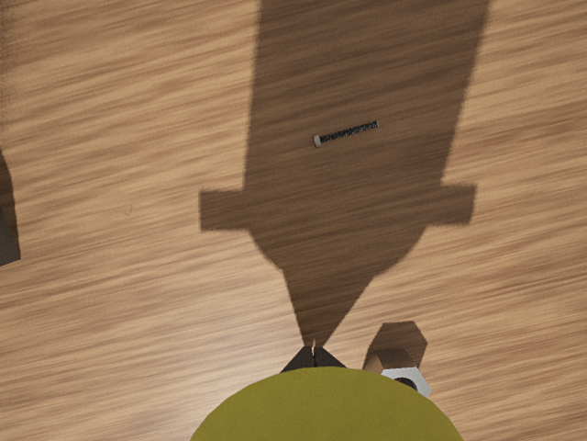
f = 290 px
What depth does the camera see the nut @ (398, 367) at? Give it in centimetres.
13.1
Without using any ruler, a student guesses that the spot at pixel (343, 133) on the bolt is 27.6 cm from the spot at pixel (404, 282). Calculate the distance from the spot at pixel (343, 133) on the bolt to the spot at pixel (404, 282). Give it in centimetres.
7.4
